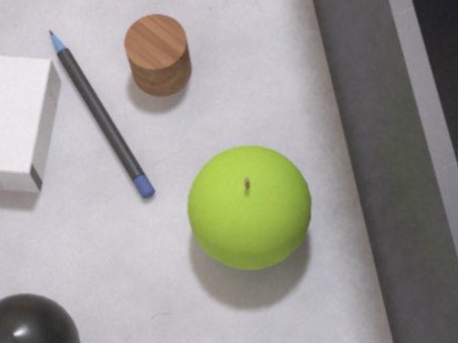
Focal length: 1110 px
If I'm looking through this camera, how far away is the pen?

About 64.5 cm

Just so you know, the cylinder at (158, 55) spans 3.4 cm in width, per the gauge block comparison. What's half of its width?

1.7 cm

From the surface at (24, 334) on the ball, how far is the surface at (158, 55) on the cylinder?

About 17.7 cm

